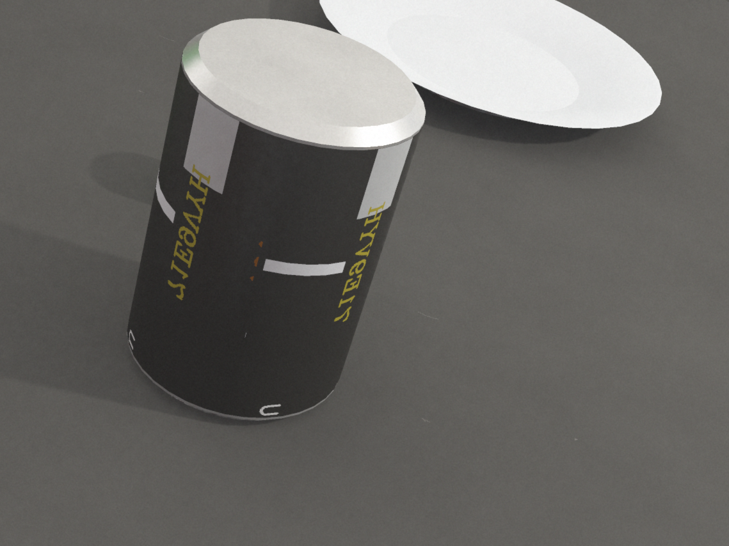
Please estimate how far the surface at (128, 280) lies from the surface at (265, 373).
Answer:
About 86 mm
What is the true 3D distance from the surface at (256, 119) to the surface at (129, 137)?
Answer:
About 202 mm
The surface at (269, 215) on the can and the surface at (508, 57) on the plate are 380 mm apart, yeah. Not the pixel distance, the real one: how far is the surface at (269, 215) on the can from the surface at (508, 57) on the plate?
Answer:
380 mm
